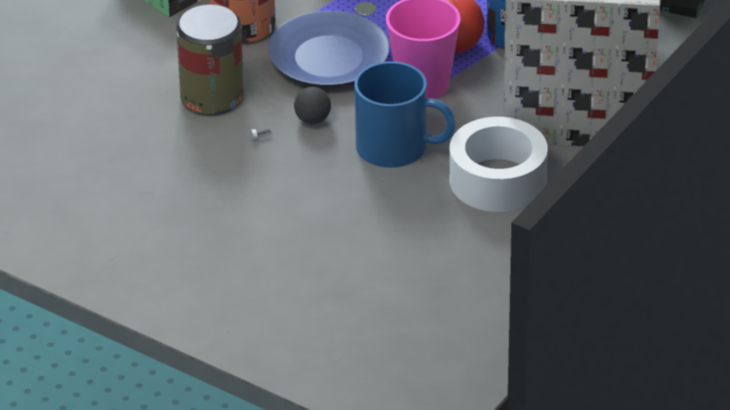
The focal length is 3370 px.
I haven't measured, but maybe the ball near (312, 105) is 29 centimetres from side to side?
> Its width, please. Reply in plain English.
The true width of the ball near (312, 105) is 4 centimetres.
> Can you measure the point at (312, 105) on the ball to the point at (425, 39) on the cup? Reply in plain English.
Between the point at (312, 105) on the ball and the point at (425, 39) on the cup, the distance is 17 centimetres.
